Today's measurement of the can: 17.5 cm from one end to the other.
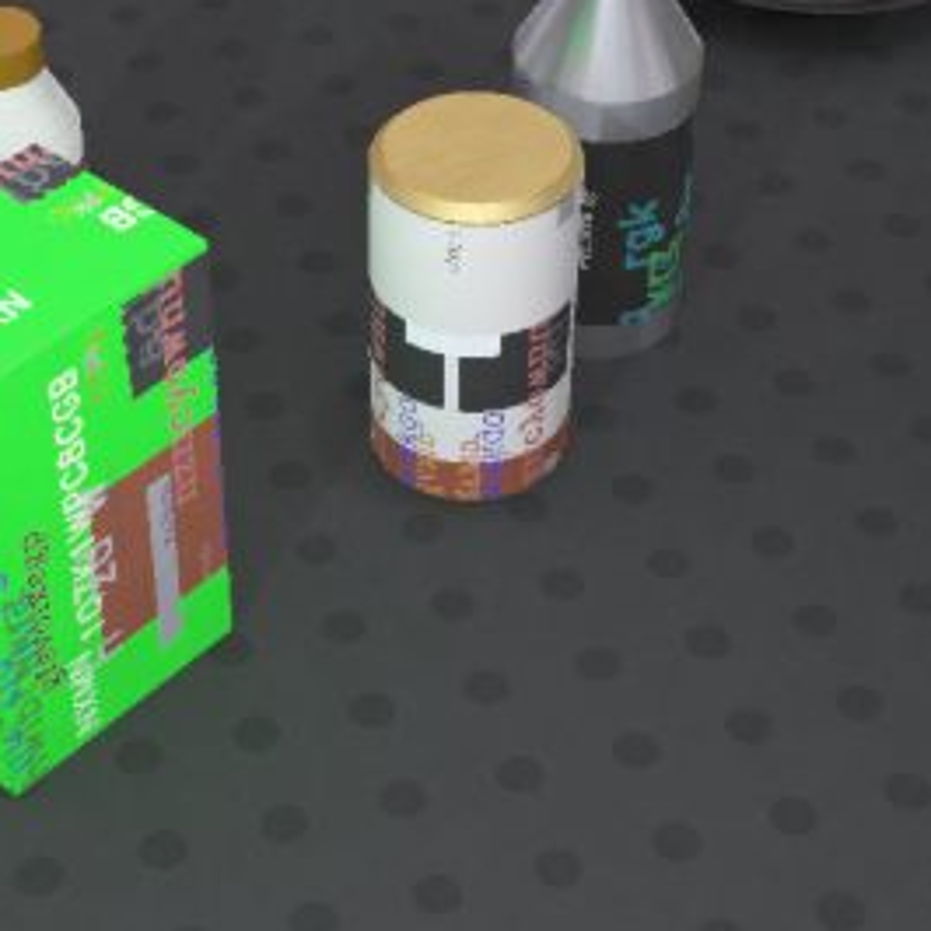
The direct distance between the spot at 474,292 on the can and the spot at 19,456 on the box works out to 22.3 cm.
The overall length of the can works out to 17.5 cm.
